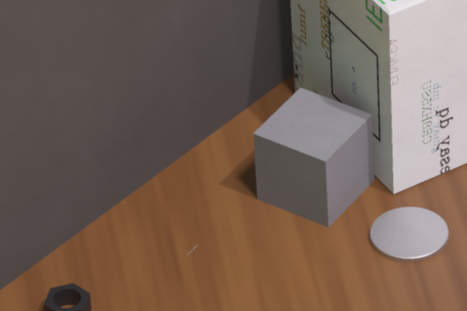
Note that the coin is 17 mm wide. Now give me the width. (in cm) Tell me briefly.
1.7 cm

